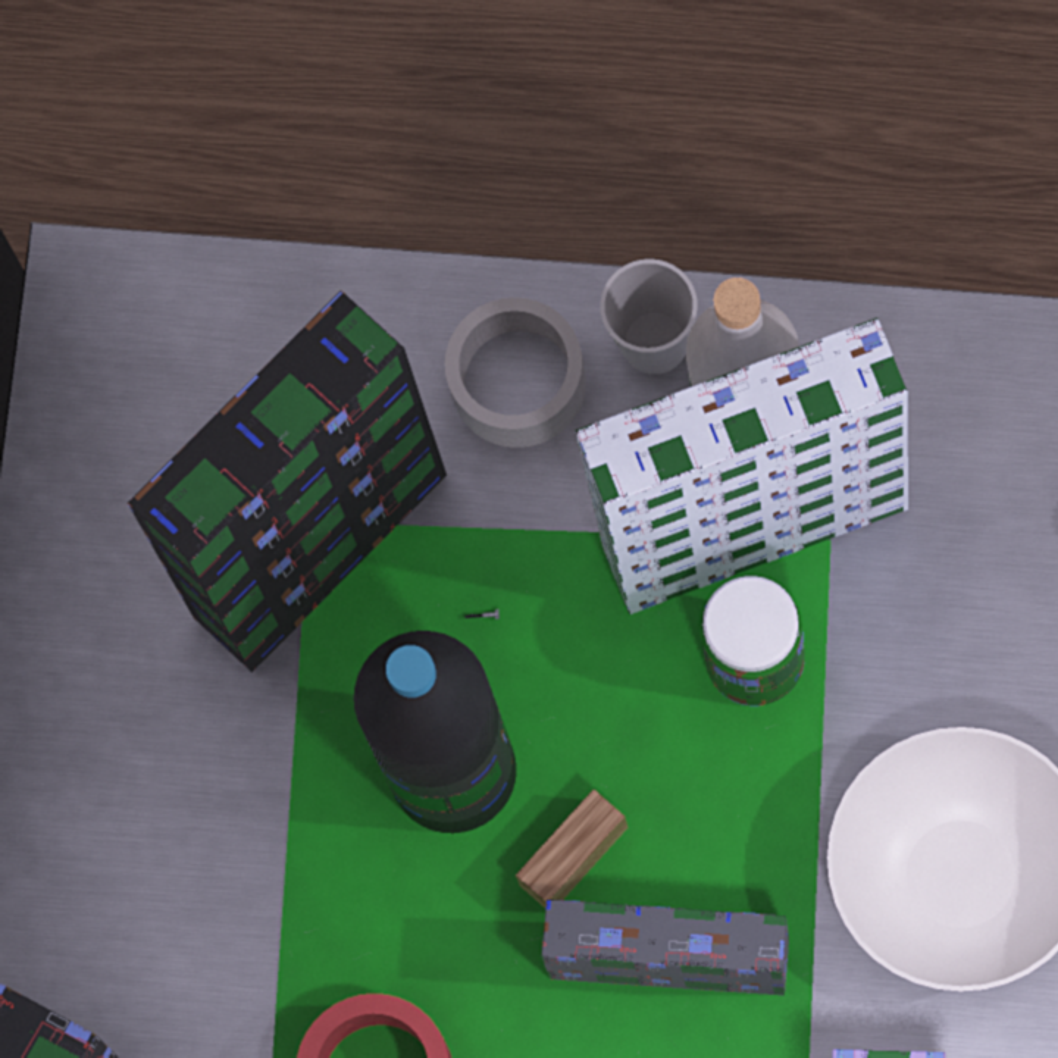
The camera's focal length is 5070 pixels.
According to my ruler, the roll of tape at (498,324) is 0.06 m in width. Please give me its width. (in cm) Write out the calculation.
Actual size = 6.0 cm (your figure)
No estimate is needed, so the answer is 6.0 cm.
